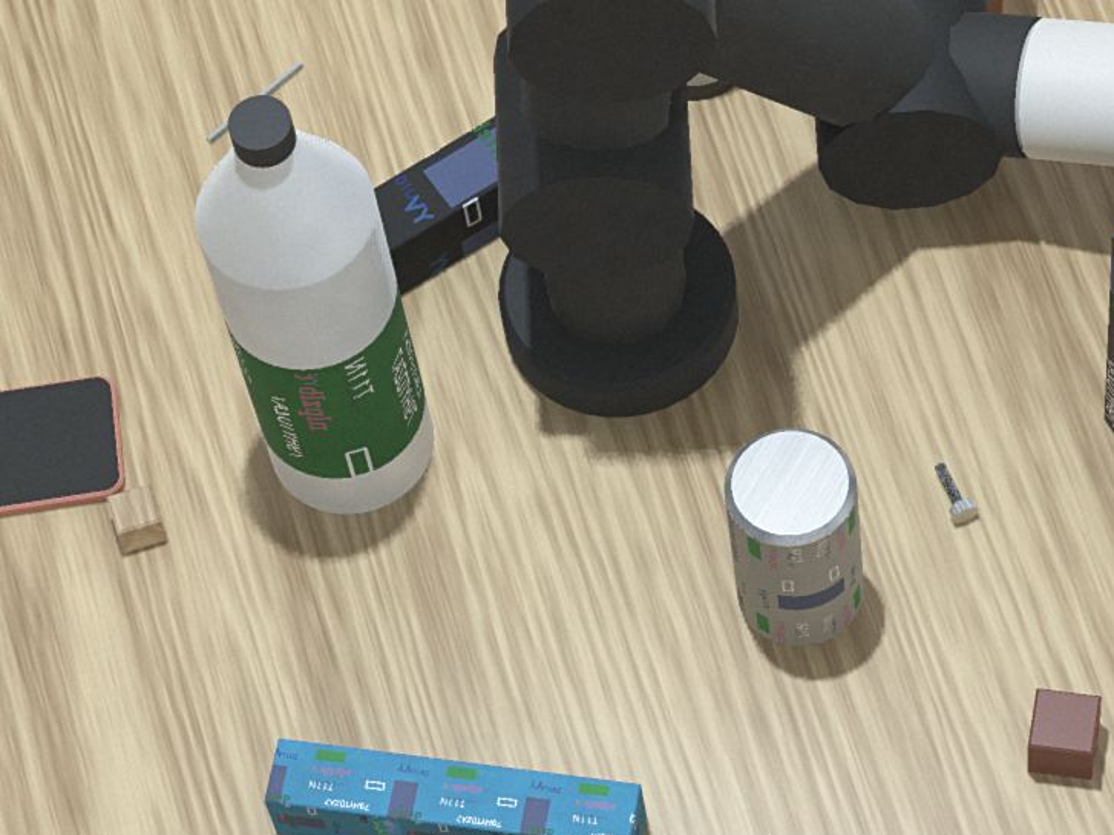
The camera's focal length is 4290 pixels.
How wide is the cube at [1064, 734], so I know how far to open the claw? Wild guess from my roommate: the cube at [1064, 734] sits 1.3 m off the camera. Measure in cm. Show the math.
Distance: about 215.7 cm
Opposite edges: (1030, 729), (1098, 738)
Span in the image = sqrt((1098 - 1030)^2 + (738 - 729)^2) = 69 px
True span = distance * span in the image / focal length = 215.7 * 69 / 4290 = 3.5 cm
